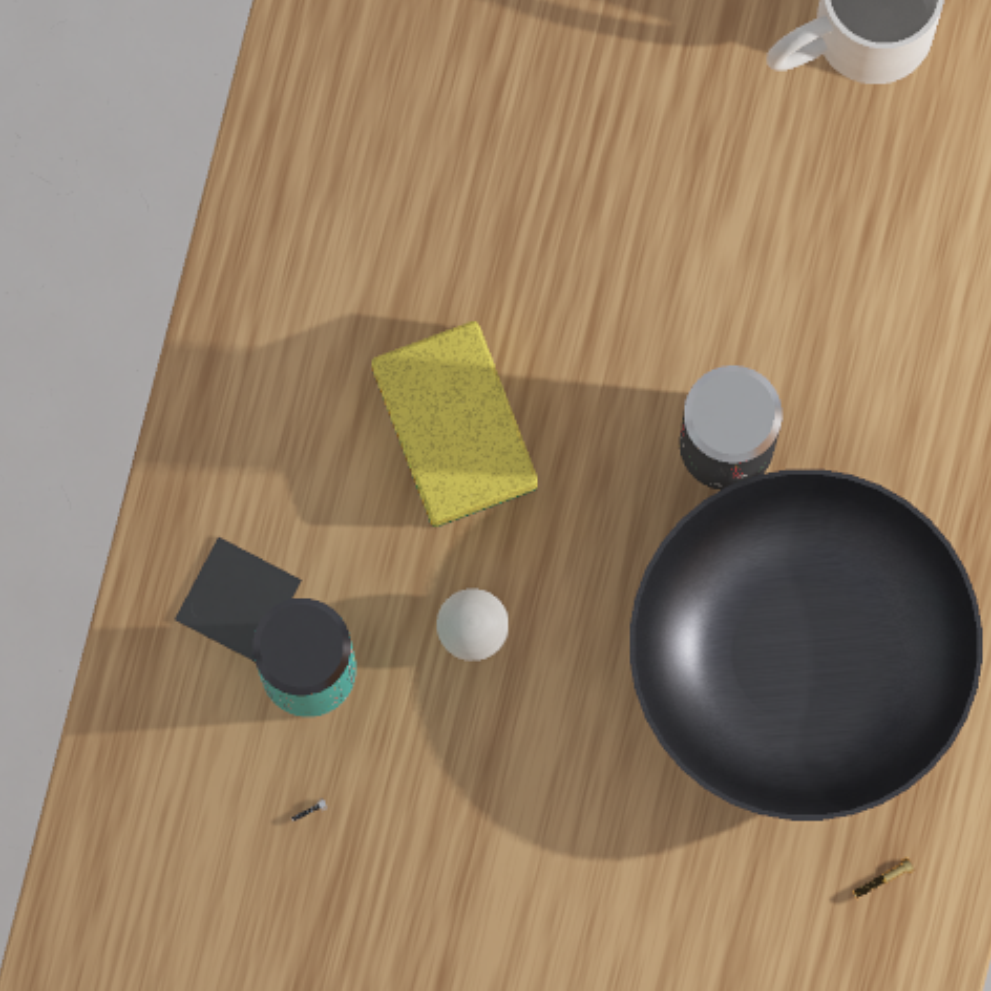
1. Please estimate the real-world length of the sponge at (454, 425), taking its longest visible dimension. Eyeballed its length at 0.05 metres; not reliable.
0.1 metres
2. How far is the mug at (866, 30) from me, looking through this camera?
4.3 metres
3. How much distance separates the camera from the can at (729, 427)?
4.14 metres
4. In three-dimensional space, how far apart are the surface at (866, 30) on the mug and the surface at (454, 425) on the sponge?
0.32 metres
